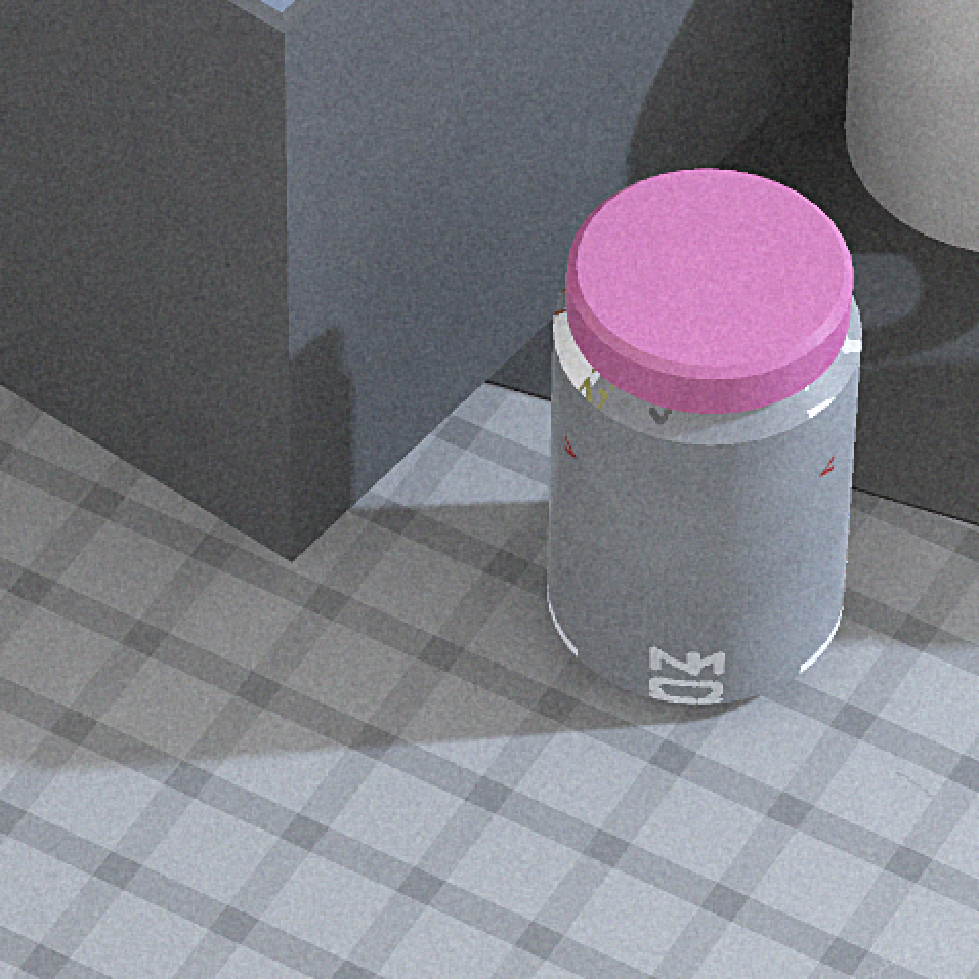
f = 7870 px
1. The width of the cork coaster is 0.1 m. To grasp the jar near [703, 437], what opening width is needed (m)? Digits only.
0.07
